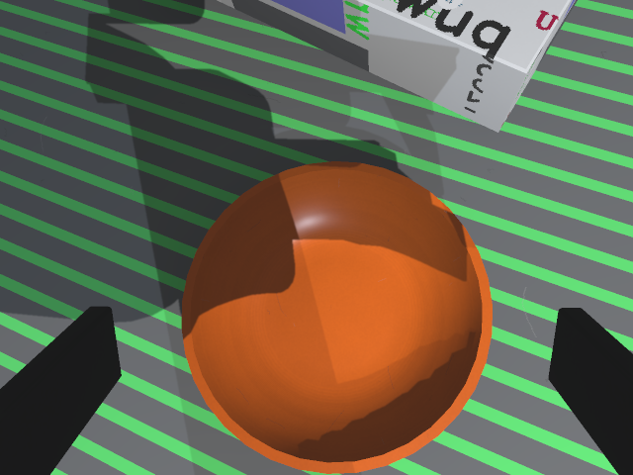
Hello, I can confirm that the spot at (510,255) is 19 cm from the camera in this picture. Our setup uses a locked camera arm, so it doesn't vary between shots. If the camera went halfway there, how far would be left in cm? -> 9.5
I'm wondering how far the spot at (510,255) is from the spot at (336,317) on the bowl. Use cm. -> 7.2
